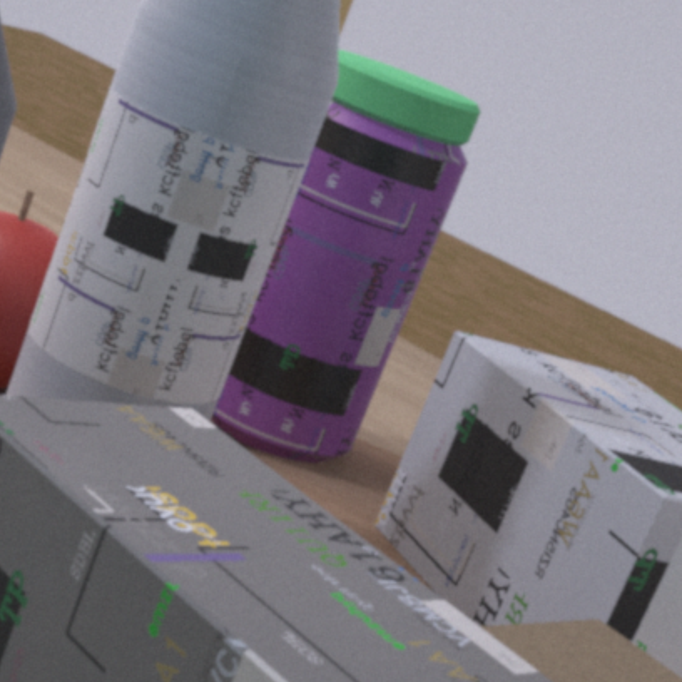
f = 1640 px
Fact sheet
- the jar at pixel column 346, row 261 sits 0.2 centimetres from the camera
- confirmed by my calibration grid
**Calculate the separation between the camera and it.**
About 56.1 centimetres, going by the photo. Is 0.2 centimetres a typo?

